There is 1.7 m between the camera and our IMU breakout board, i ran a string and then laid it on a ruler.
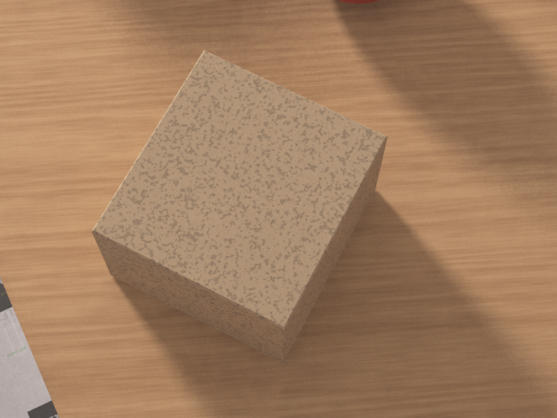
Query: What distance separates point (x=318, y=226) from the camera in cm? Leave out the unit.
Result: 51.4
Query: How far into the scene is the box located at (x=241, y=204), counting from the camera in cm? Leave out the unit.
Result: 51.7
